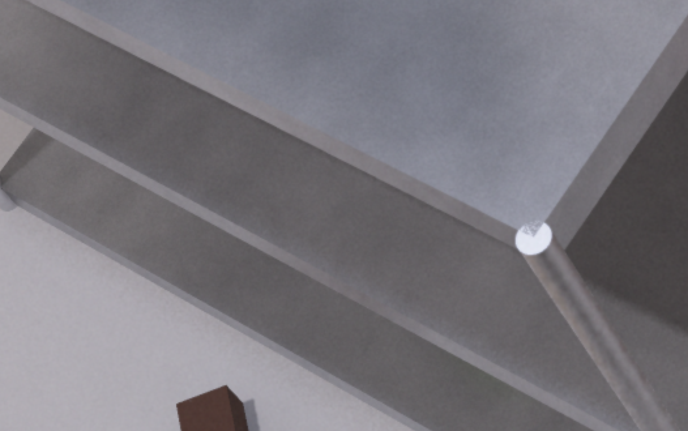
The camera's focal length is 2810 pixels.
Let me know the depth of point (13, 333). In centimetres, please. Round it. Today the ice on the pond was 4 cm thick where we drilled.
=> about 122 cm
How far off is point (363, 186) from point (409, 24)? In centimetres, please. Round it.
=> about 18 cm
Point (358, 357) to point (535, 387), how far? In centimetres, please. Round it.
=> about 22 cm
